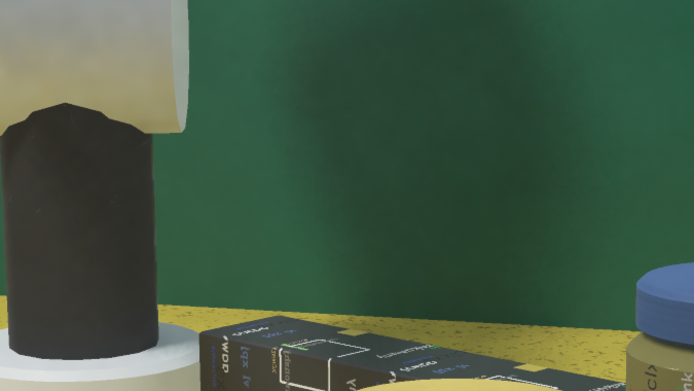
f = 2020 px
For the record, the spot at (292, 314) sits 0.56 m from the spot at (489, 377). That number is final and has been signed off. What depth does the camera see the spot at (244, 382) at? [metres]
roughly 0.697 m
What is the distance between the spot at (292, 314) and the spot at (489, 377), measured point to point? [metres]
0.56 m
